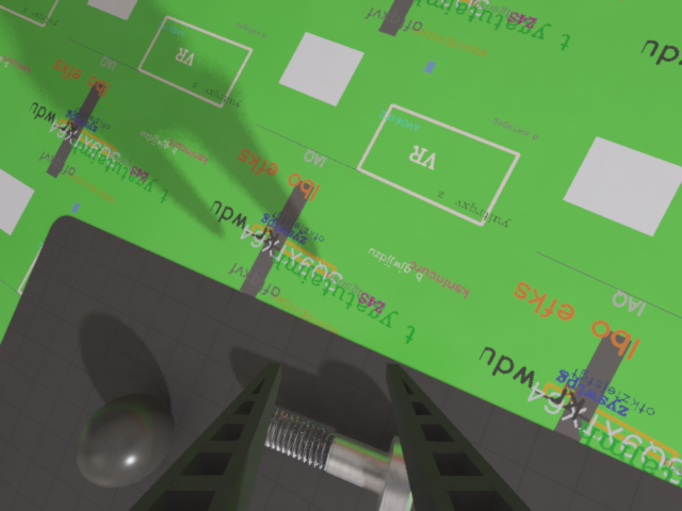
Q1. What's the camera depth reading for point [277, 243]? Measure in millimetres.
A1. roughly 175 millimetres

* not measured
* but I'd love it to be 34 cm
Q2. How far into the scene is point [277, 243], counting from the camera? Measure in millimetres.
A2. roughly 175 millimetres

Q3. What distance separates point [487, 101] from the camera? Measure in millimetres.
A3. roughly 161 millimetres

